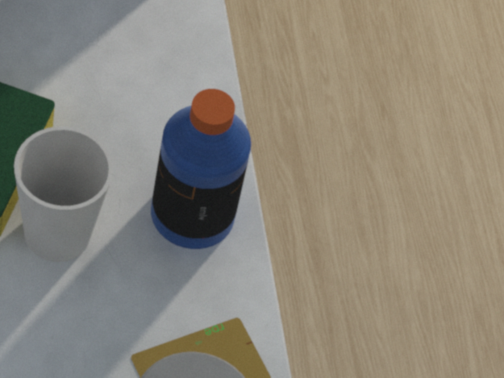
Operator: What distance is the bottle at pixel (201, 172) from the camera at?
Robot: Around 4.6 ft.
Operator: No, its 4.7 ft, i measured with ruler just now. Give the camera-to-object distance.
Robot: 4.7 ft.
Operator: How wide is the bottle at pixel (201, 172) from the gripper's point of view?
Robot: Around 0.2 ft.
